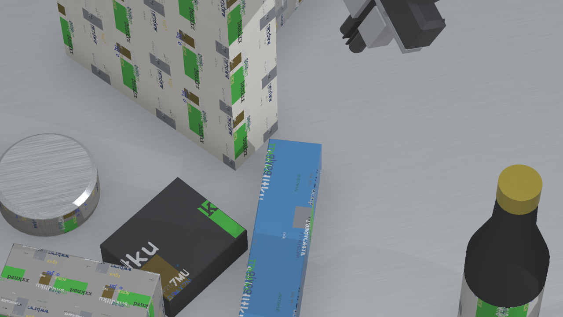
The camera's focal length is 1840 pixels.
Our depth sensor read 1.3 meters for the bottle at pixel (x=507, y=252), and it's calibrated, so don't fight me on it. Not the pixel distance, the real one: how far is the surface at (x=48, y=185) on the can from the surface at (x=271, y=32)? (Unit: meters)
Straight line: 0.22 meters.
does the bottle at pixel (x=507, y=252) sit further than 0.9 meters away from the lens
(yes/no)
yes
